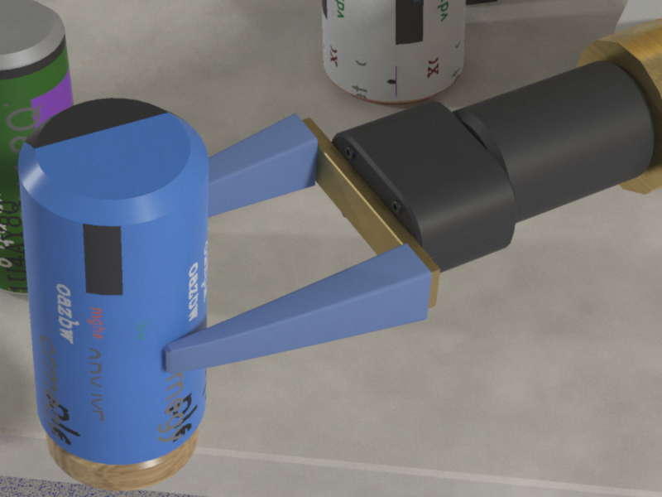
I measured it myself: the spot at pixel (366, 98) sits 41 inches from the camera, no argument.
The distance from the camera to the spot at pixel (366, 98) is 41 inches.
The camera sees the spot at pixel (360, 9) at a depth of 39.7 inches.
